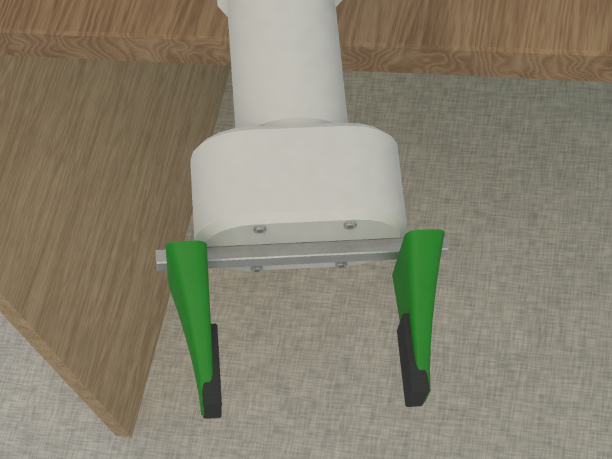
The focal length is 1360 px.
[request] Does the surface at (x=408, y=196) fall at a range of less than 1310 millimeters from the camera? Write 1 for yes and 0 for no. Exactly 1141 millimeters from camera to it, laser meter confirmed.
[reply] 1
